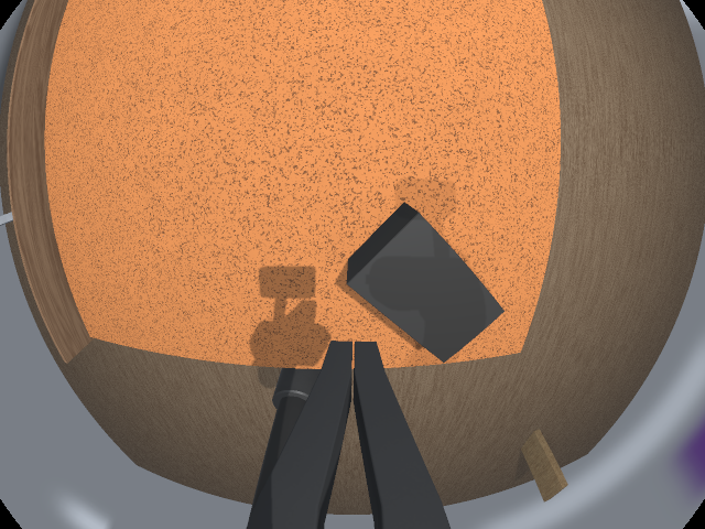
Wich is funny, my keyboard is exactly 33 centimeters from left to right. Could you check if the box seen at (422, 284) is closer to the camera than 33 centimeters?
yes
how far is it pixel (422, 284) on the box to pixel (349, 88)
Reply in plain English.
~25 centimeters
